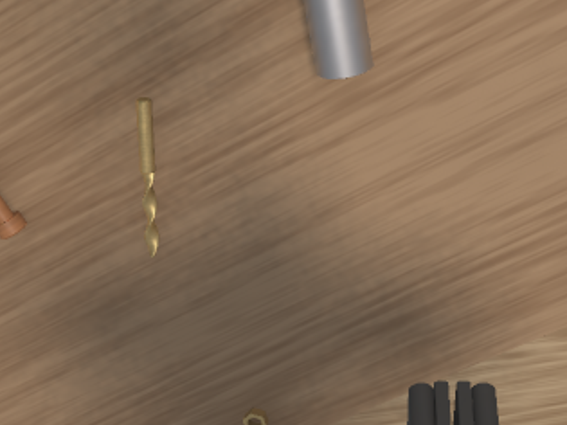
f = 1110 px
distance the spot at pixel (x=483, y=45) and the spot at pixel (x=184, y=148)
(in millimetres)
123 mm
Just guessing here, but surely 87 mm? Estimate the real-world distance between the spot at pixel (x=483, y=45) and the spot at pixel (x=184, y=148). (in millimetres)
123 mm
